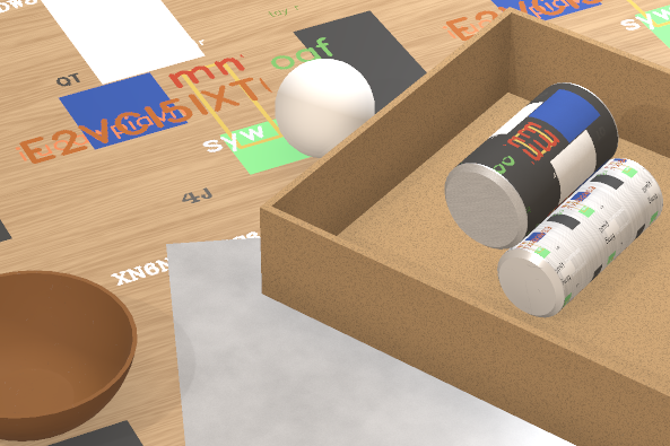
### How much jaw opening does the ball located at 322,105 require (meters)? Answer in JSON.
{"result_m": 0.07}

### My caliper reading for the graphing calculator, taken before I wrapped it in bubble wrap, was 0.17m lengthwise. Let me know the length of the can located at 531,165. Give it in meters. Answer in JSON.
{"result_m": 0.13}

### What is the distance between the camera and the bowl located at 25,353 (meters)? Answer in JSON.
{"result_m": 1.77}

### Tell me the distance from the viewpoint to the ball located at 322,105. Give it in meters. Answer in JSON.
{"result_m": 1.9}

